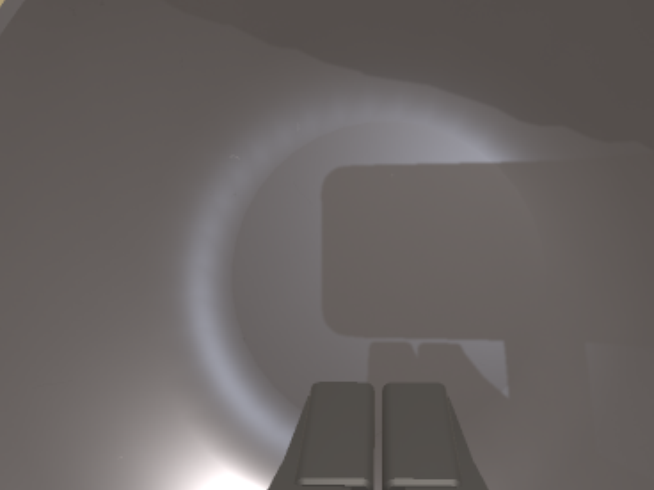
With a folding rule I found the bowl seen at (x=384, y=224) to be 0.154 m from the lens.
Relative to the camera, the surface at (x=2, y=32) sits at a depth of 0.133 m.
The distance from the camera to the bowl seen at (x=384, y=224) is 0.154 m.
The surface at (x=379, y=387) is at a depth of 0.155 m.
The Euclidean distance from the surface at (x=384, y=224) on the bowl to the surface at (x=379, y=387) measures 0.035 m.
